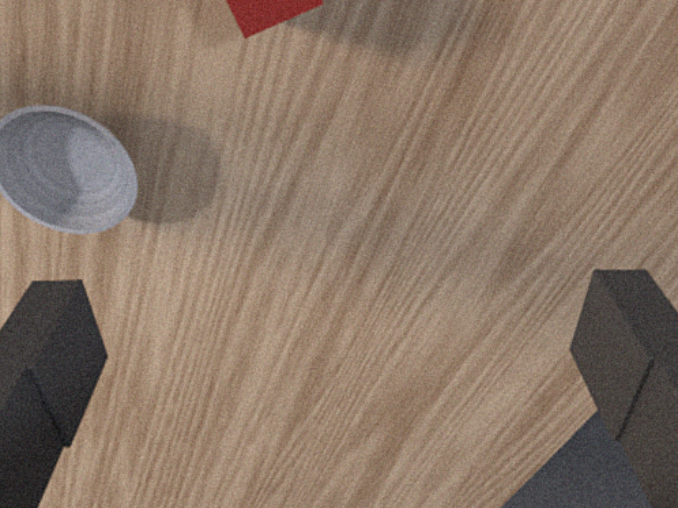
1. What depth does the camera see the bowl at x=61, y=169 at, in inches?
13.3 inches
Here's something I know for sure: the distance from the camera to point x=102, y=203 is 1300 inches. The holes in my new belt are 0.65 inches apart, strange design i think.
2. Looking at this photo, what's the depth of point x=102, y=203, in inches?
Roughly 13.5 inches. The 1300 inches figure must have the wrong number or unit.
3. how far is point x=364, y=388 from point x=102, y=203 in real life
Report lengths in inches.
9.7 inches
